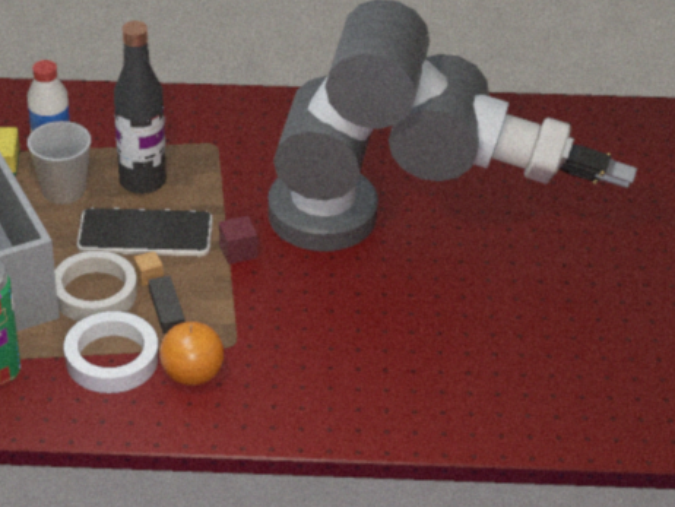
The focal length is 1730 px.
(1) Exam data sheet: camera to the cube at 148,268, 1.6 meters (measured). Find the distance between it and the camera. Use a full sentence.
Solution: In camera coordinates, the cube at 148,268 has a depth of 1.6 meters.
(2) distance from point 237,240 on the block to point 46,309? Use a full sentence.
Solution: As the crow flies, point 237,240 on the block to point 46,309 is 0.19 meters.
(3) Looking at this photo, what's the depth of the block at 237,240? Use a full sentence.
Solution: Measured from the camera, the block at 237,240 is 1.62 meters away.
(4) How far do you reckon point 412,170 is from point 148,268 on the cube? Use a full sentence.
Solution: Taking depth into account, point 148,268 on the cube and point 412,170 are 0.26 meters apart.
